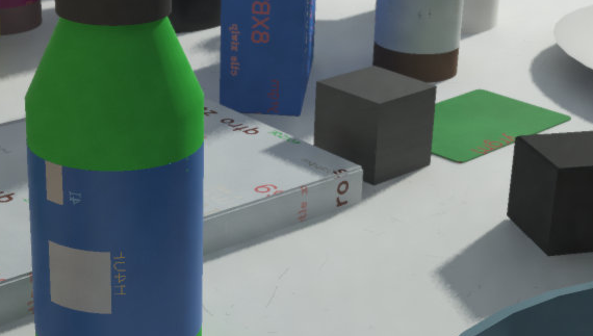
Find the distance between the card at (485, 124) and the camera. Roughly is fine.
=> 0.55 metres
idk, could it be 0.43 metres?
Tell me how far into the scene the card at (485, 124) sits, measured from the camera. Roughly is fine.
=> 0.55 metres
